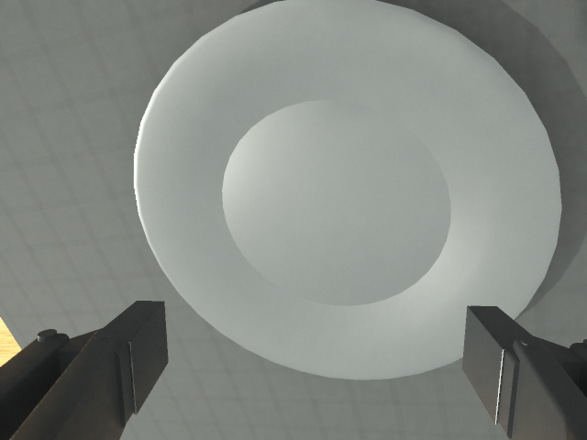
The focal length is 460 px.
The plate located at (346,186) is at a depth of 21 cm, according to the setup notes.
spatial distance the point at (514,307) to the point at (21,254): 28.2 cm
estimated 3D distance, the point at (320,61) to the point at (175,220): 10.7 cm
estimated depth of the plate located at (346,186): 21 cm
